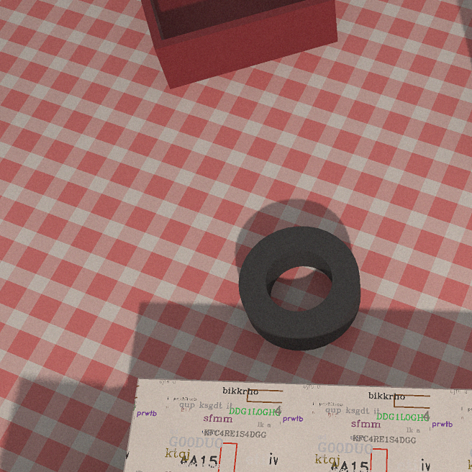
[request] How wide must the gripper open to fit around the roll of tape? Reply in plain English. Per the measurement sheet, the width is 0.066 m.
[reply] That's given as 0.066 m.
